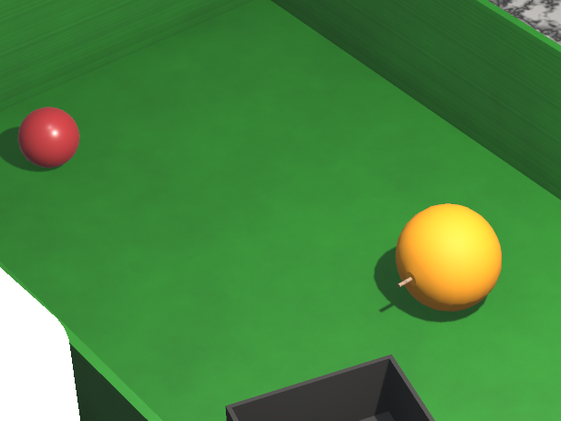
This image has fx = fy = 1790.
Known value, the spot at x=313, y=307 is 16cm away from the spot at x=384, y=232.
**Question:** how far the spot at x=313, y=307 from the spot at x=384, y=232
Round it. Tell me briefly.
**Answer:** Straight line: 16cm.

